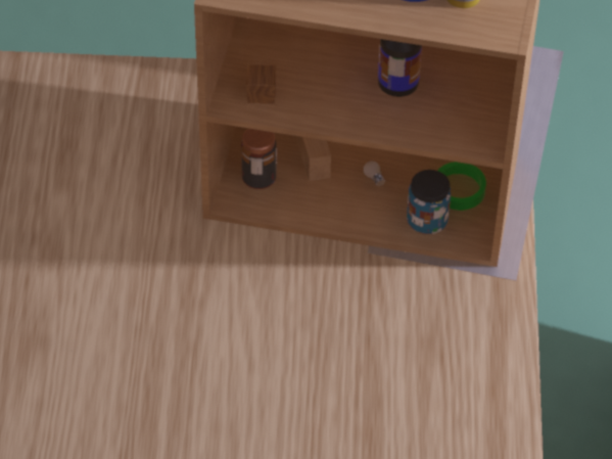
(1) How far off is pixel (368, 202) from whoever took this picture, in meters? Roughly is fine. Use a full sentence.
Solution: Measured from the camera, pixel (368, 202) is 3.7 meters away.
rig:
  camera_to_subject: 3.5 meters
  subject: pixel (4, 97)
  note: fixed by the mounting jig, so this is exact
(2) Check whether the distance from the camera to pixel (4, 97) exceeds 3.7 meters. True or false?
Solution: false
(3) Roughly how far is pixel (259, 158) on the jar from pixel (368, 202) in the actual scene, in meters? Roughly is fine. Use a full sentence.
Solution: The 3D distance between pixel (259, 158) on the jar and pixel (368, 202) comes to 0.2 meters.
